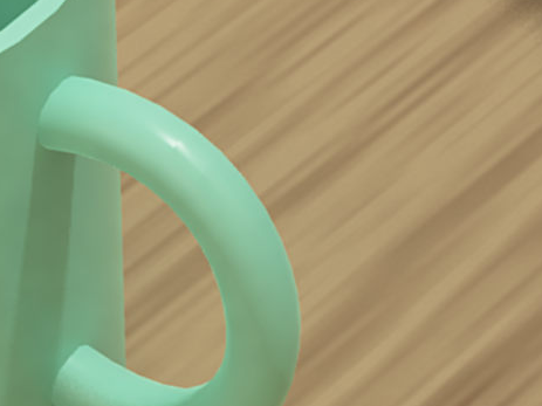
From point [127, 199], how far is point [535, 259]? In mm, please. 67 mm.
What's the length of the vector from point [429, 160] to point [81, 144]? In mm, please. 120 mm.
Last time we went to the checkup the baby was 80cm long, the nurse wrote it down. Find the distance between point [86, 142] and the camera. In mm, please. 395 mm.
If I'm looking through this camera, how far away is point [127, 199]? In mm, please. 498 mm.
